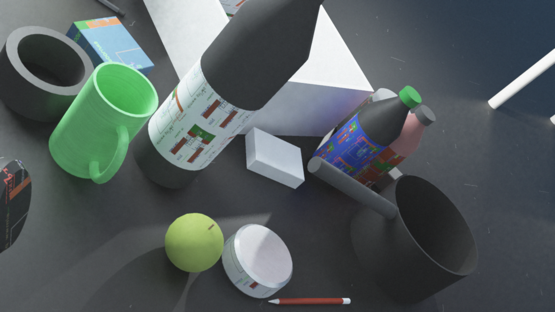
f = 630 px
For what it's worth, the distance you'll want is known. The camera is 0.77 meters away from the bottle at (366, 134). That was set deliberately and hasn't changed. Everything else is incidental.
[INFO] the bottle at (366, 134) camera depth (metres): 0.77
